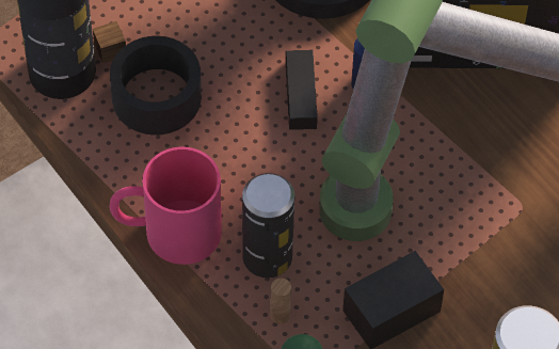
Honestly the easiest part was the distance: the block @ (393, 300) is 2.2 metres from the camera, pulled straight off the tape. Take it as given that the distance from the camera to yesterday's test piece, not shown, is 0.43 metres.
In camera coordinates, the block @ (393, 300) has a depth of 2.2 metres.
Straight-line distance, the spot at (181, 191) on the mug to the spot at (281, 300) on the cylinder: 0.2 metres.
